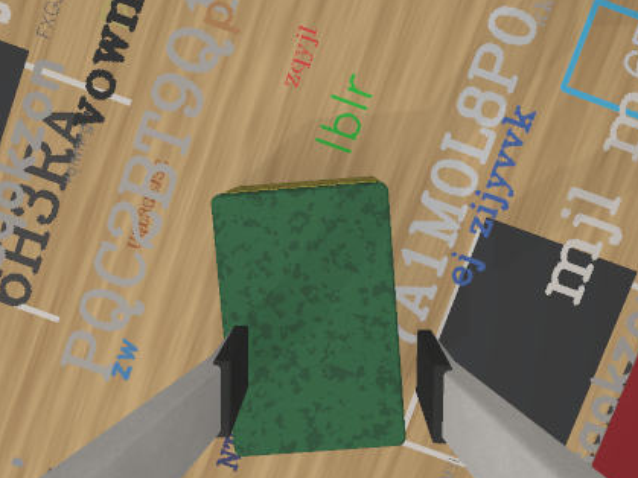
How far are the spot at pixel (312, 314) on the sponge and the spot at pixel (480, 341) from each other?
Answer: around 9 centimeters
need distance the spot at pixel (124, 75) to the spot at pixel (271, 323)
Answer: around 12.7 centimeters
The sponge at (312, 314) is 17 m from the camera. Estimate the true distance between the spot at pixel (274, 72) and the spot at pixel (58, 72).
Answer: around 9.7 centimeters
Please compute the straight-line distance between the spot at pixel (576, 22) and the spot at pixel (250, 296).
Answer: around 18.1 centimeters
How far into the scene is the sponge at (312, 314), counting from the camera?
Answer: About 17.4 centimeters, going by the photo. Is 17 m a typo?
